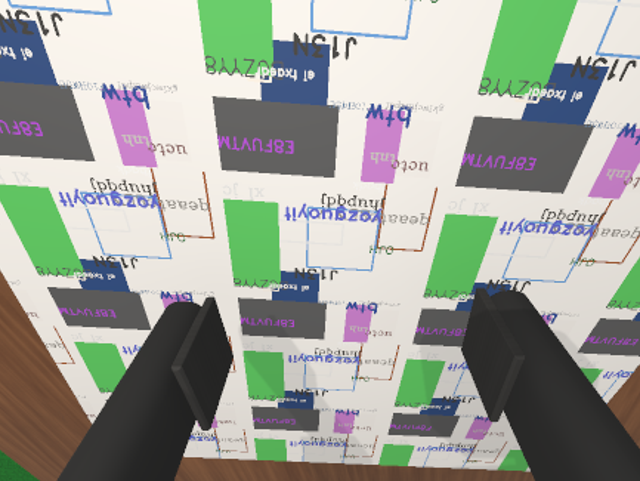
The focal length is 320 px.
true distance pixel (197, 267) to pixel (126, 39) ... 2.2 inches.
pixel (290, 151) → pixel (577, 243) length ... 3.2 inches.
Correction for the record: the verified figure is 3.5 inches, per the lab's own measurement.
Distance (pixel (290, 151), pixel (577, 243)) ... 3.5 inches.
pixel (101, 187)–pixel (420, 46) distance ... 3.5 inches.
